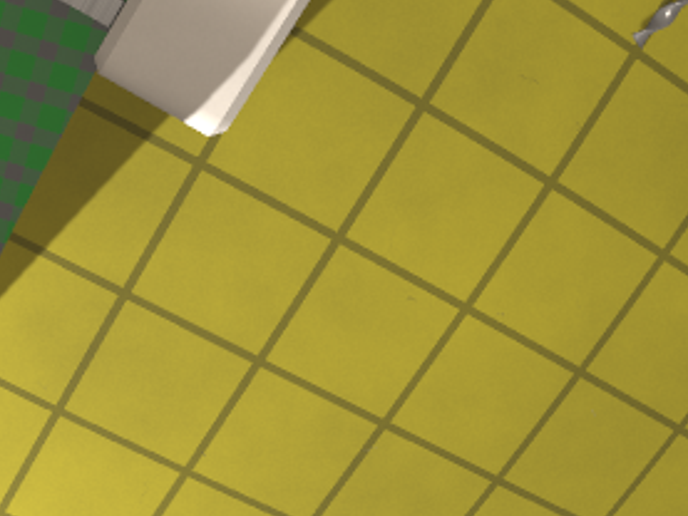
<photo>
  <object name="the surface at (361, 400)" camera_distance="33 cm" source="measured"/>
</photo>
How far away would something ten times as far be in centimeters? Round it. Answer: 330 cm
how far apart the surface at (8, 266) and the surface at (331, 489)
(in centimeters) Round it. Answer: About 12 cm
